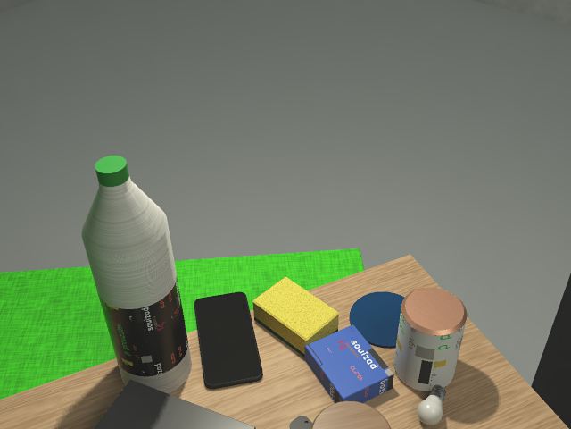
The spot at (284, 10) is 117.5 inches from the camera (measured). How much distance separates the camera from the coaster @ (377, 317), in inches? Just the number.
27.8
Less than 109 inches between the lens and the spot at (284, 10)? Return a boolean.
false
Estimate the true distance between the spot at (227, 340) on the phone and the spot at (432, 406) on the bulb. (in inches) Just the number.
8.4
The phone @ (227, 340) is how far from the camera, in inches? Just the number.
26.8
